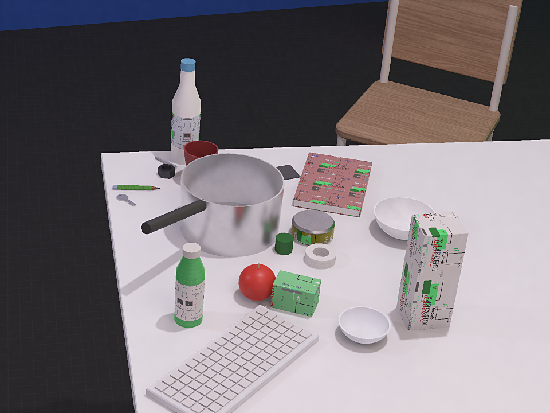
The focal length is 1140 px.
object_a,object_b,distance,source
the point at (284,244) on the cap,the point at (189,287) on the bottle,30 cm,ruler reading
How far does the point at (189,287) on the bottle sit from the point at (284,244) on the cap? 30 cm
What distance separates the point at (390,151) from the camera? 257 cm
